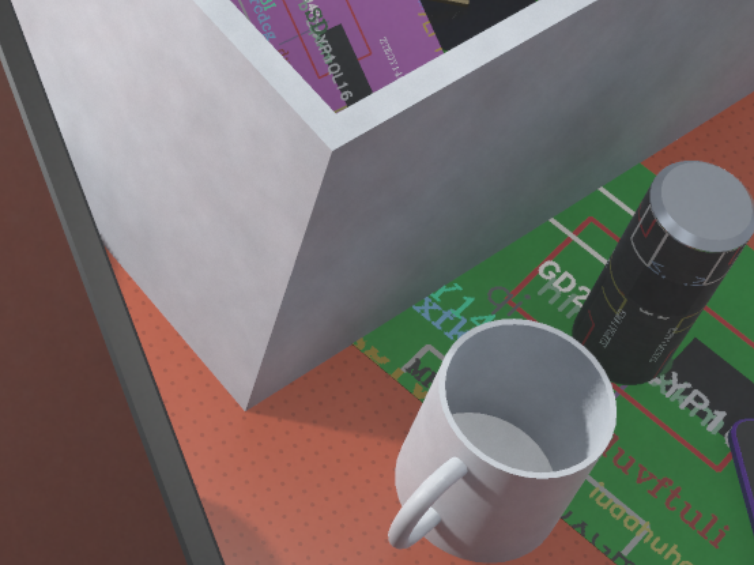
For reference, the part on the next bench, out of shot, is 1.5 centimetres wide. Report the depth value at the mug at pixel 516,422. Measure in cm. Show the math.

Physical size ≈ 8.1 cm
Edges: (420, 411), (578, 487)
Size in the image = √((578 - 420)² + (487 - 411)²) = 175 px
Focal length ≈ 2040 px
Depth = focal length × physical size / size in the image = 2040 × 8.1 / 175 = 94.4 cm
